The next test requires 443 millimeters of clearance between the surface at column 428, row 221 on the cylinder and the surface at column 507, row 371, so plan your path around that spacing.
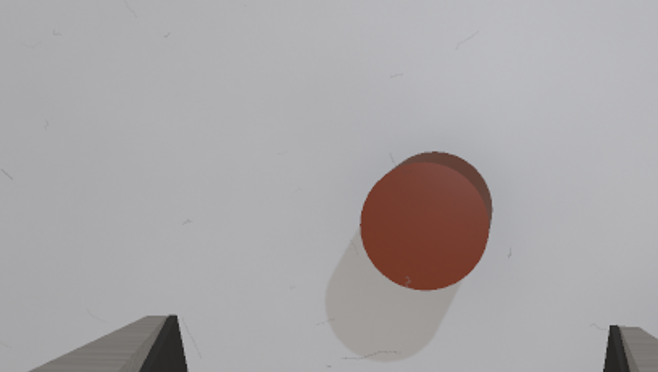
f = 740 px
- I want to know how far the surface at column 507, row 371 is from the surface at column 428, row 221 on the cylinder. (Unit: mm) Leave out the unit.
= 56
